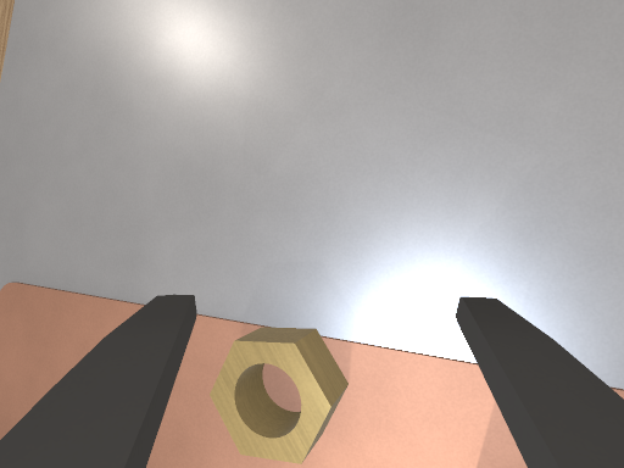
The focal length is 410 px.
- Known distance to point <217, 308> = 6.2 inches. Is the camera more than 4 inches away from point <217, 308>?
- yes
